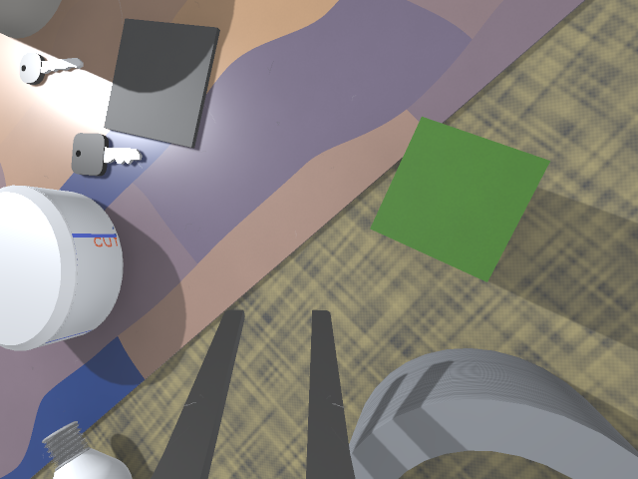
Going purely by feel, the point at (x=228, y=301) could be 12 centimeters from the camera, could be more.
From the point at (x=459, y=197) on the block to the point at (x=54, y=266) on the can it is 18 centimeters.
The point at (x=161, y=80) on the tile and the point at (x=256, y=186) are 8 centimeters apart.
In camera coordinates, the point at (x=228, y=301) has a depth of 17.6 centimeters.
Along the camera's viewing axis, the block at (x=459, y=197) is 10.8 centimeters out.
